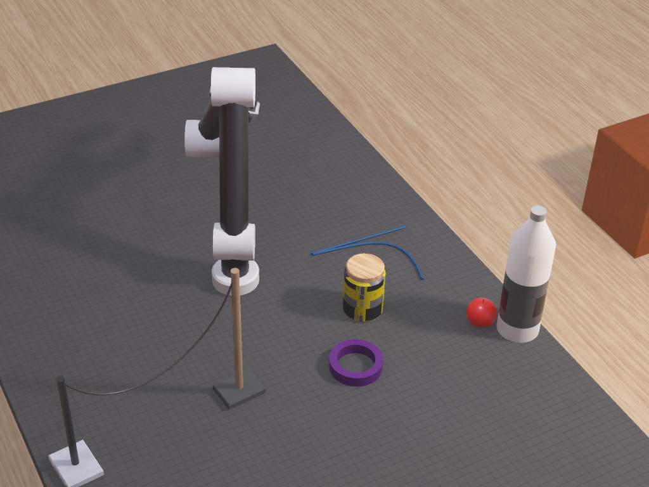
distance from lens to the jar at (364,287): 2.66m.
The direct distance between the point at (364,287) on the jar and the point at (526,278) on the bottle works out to 0.37m.
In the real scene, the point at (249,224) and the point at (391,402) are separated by 0.54m, point to point.
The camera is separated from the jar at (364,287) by 2.66m.
